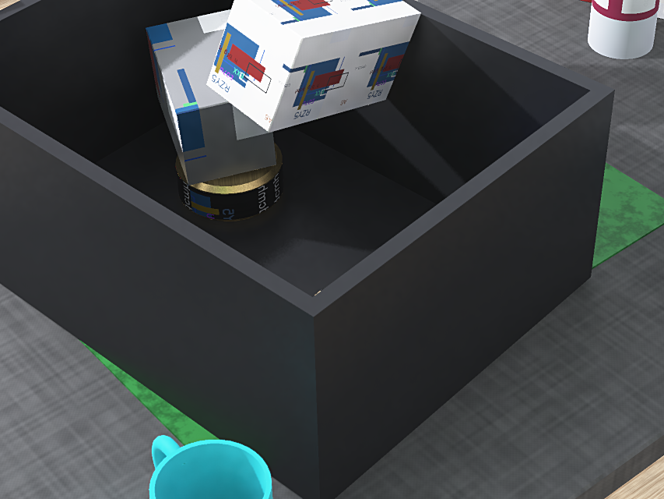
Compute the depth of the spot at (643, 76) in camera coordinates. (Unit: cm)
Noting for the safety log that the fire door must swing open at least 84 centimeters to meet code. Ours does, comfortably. 131.5 cm.
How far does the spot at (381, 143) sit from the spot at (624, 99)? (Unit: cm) 24.5 cm.
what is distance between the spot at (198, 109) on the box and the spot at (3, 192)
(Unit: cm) 15.9 cm.
